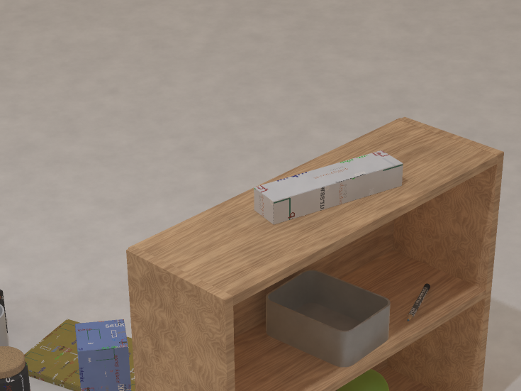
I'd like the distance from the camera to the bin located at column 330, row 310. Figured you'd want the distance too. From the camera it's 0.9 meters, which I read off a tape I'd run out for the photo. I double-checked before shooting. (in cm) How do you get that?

Distance from the camera: about 90.0 cm (from the question)
So the depth is 90.0 cm.
